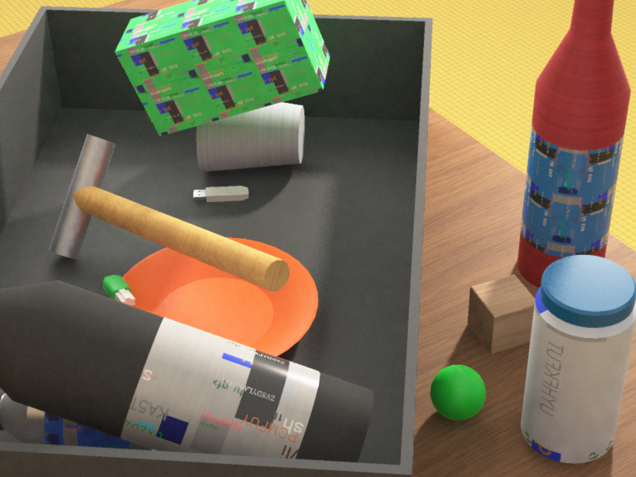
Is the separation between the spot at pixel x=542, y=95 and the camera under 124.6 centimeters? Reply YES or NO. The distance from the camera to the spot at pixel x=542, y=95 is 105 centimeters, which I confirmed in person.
YES
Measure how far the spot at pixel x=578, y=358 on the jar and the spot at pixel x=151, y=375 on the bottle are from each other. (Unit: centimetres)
30.8 centimeters
